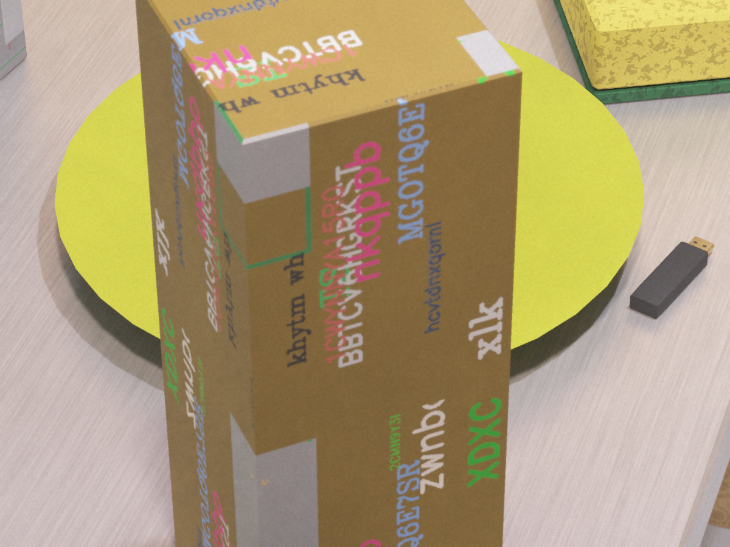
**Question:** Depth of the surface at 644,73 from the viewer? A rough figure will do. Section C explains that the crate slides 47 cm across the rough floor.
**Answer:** 96 cm

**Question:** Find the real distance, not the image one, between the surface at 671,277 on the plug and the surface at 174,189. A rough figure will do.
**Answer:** 26 cm

